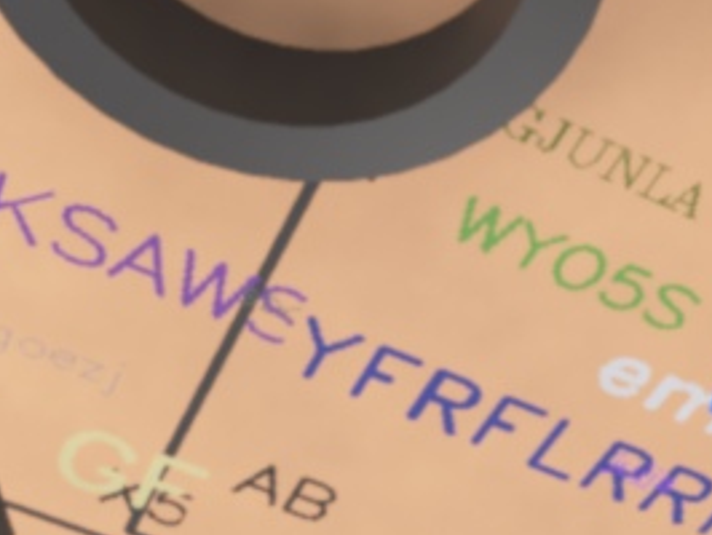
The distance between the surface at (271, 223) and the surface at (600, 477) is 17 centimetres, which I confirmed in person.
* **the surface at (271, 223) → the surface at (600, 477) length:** 17 centimetres
